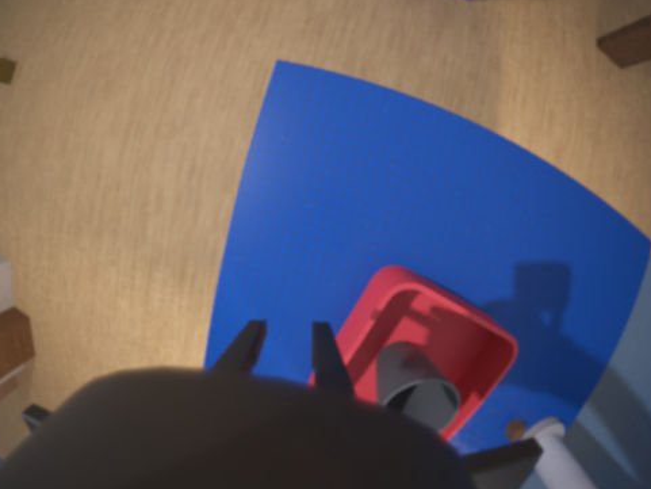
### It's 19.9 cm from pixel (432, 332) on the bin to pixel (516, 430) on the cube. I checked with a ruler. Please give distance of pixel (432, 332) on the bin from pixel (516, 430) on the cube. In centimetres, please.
19.9

